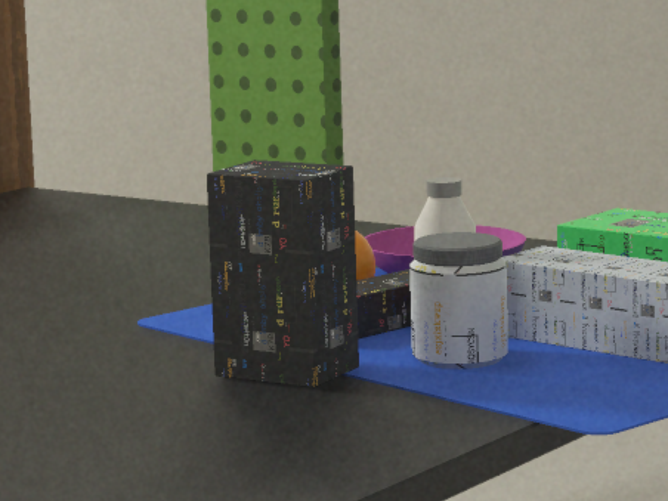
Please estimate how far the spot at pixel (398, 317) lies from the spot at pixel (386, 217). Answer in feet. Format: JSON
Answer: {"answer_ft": 8.9}
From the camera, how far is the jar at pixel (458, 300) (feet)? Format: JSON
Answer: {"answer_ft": 6.4}
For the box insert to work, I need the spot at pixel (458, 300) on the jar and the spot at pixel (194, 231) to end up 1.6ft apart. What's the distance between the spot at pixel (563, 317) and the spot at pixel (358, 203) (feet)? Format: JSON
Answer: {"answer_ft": 9.1}
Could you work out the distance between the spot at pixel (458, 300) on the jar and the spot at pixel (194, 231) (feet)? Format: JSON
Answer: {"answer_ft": 2.3}
